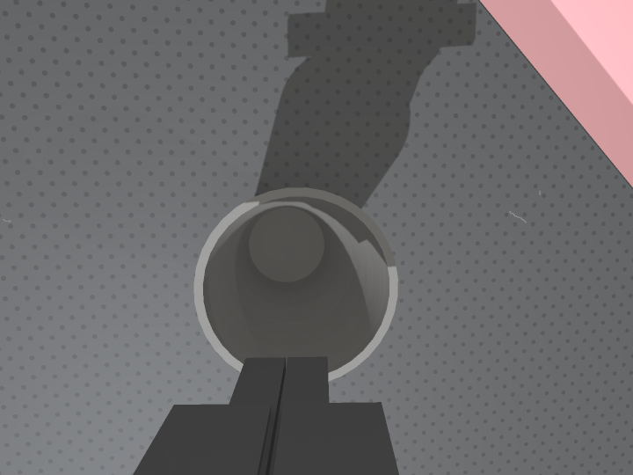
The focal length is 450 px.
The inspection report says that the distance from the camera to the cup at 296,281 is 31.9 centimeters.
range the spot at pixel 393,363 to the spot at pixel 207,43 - 26 centimeters.
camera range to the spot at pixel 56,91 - 29.3 centimeters.
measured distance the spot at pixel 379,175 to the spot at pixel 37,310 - 25.3 centimeters.
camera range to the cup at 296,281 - 31.9 centimeters.
